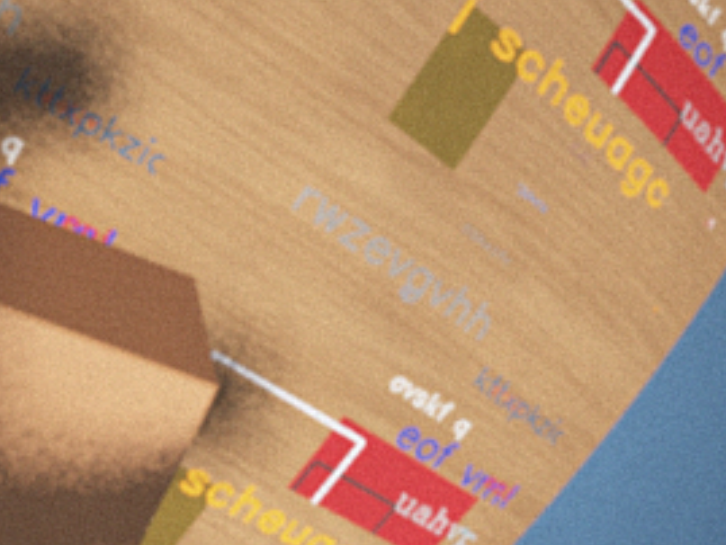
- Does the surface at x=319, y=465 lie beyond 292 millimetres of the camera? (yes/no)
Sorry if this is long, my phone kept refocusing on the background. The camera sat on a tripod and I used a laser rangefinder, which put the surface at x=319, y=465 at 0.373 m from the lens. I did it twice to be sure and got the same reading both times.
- yes
